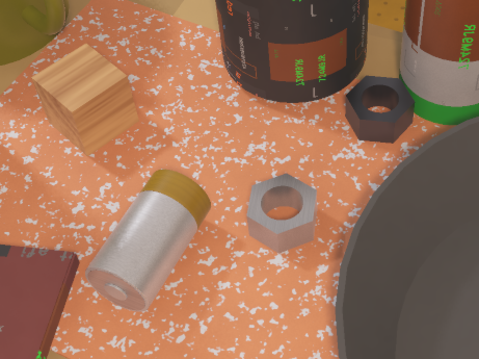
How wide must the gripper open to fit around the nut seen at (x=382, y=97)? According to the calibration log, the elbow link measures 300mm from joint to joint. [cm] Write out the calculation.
Depth ≈ 46.1 cm
Opposite edges: (345, 106), (413, 112)
Size in the image = √((413 - 345)² + (112 - 106)²) = 68 px
Focal length ≈ 870 px
Actual size = depth × size in the image / focal length = 46.1 × 68 / 870 = 3.6 cm
